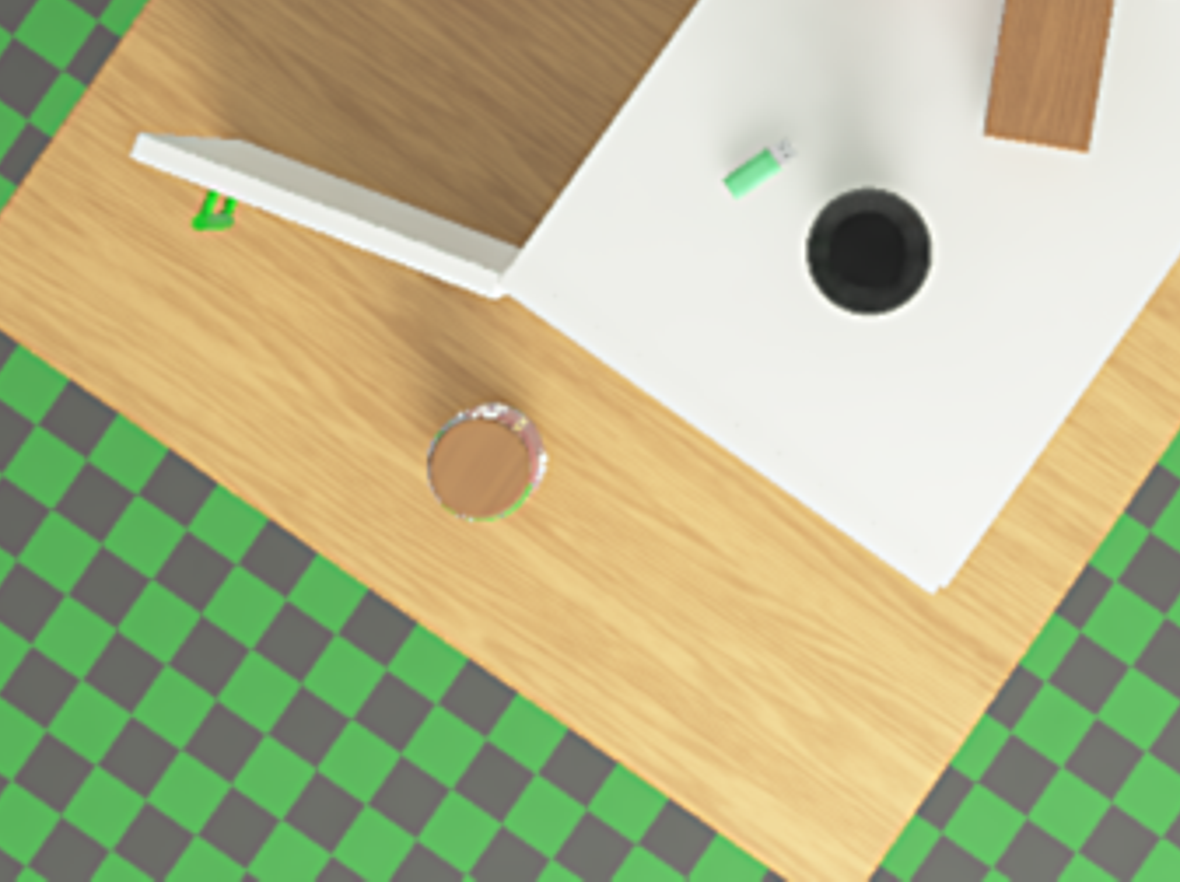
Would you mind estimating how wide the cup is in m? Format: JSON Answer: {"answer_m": 0.07}
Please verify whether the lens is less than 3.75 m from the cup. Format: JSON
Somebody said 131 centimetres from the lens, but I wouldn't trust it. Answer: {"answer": true}
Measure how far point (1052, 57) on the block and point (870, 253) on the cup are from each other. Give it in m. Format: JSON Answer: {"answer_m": 0.16}
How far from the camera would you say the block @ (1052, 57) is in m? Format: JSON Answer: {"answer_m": 2.45}
